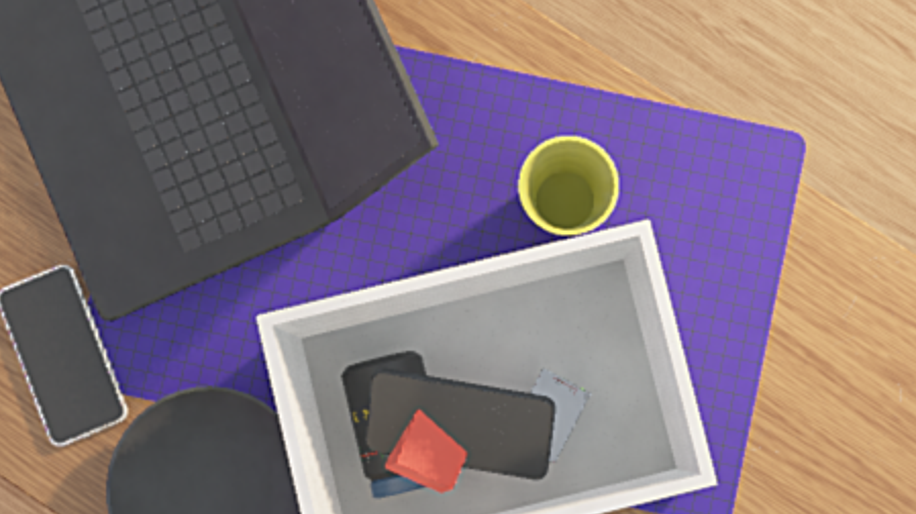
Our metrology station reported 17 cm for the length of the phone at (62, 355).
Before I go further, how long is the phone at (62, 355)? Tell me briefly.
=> 17 cm.
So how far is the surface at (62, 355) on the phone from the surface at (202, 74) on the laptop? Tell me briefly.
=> Straight line: 32 cm.
